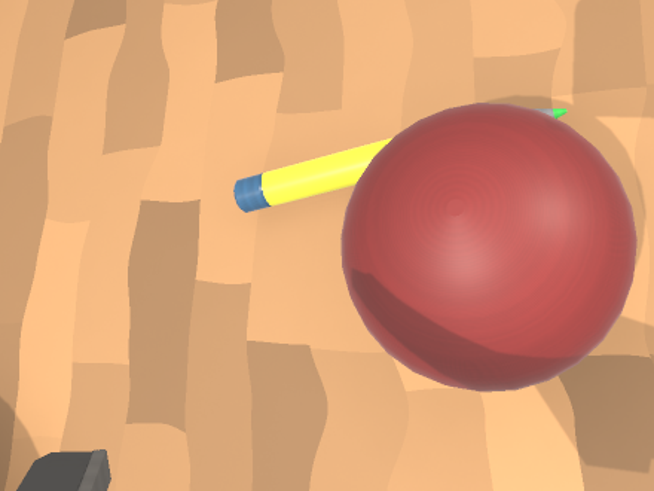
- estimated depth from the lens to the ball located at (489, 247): 5.5 inches
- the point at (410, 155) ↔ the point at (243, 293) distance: 3.7 inches
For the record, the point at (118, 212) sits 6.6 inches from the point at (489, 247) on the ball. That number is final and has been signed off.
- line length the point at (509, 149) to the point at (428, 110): 3.4 inches
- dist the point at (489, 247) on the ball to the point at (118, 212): 6.6 inches
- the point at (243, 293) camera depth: 9.8 inches
